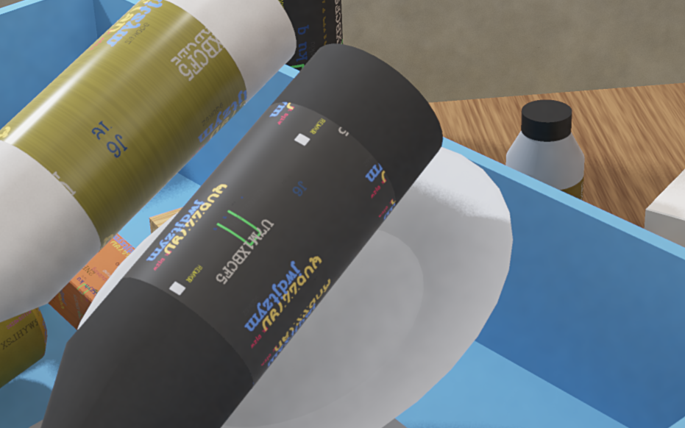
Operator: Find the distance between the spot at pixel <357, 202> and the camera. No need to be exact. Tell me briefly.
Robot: Looks like 0.72 m.
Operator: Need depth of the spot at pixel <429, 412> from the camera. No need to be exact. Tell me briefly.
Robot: 0.87 m or so.
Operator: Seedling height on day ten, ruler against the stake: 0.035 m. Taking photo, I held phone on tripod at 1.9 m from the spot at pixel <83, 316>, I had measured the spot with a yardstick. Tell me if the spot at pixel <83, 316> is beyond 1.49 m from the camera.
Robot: Yes.
